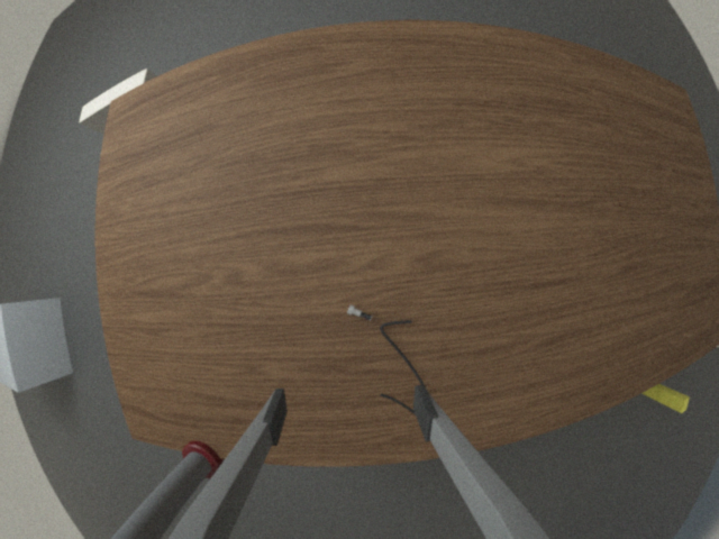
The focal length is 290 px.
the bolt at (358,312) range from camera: 43.3 cm
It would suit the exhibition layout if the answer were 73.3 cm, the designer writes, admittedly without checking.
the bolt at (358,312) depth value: 43.3 cm
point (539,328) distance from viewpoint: 43.2 cm
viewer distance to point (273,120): 44.8 cm
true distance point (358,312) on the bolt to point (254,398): 24.3 cm
